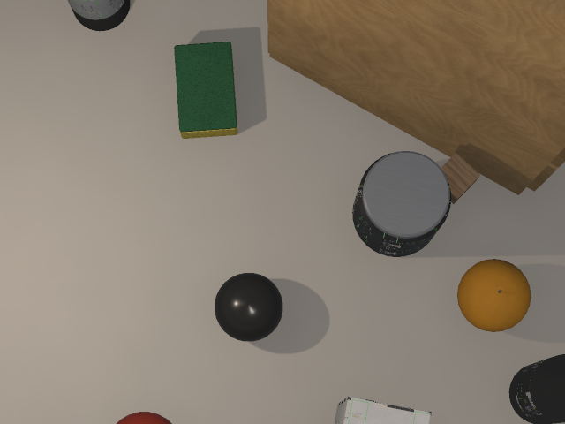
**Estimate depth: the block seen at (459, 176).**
143cm.

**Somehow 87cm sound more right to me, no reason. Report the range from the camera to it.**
143cm.

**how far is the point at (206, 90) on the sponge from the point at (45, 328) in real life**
28cm.

